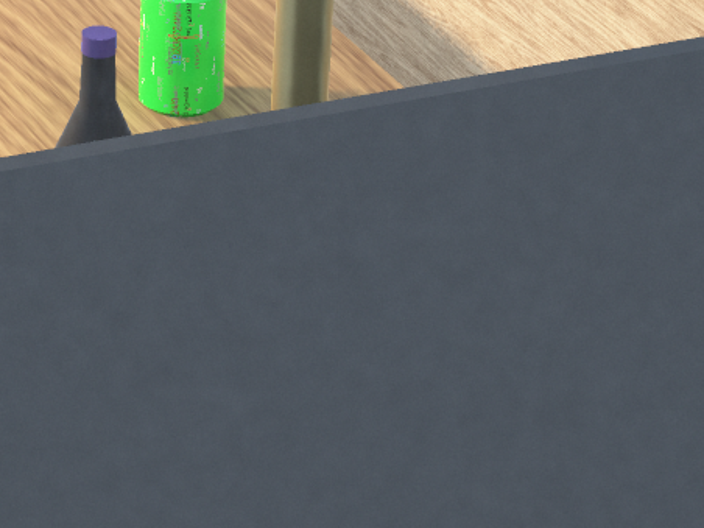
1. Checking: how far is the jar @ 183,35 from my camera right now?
roughly 4.2 meters
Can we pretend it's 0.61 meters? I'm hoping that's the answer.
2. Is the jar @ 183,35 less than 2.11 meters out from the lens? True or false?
false
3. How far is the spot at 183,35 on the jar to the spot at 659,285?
roughly 1.04 meters
